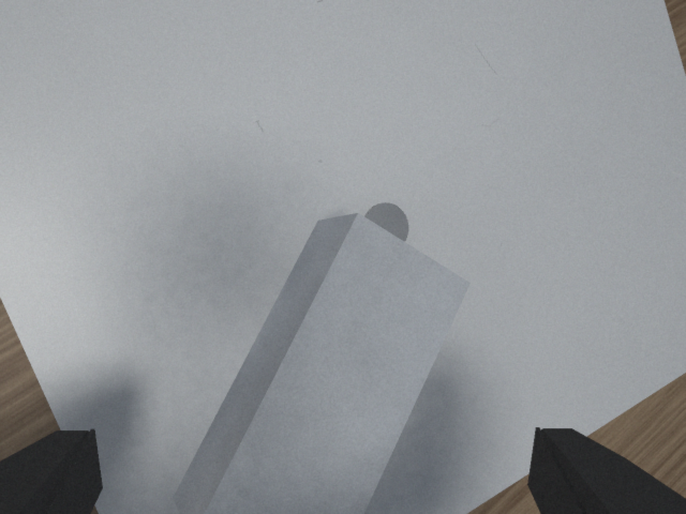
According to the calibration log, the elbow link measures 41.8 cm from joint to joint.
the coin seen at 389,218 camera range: 23.2 cm
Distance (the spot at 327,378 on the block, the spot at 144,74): 11.3 cm
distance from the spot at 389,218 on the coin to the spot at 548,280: 7.8 cm
